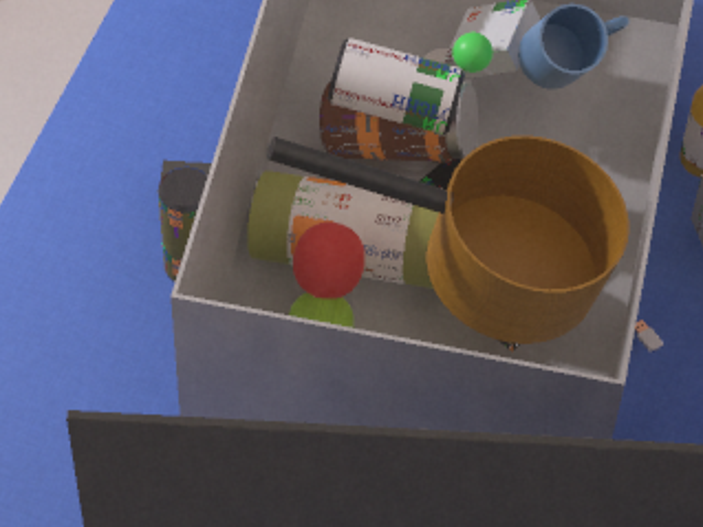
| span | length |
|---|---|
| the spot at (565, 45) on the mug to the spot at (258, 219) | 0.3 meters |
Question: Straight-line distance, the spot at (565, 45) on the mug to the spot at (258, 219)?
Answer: 0.3 meters

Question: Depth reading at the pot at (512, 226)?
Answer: 1.79 meters

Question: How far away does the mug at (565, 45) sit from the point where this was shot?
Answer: 1.9 meters

